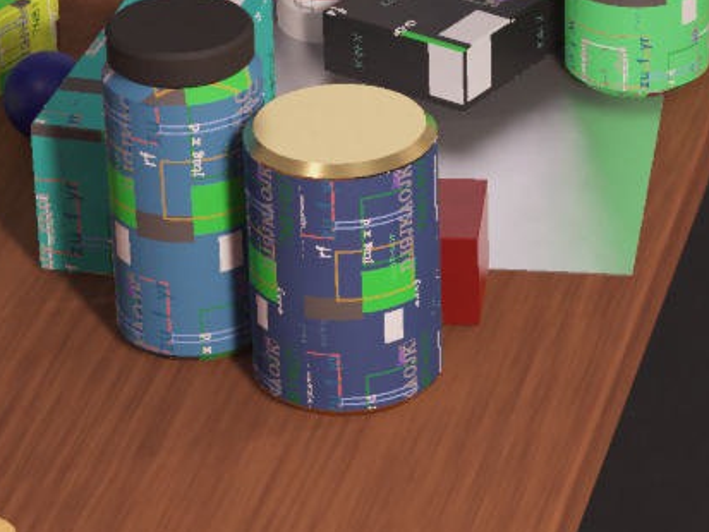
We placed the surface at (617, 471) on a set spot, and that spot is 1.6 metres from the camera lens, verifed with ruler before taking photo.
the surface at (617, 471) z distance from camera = 1.6 metres
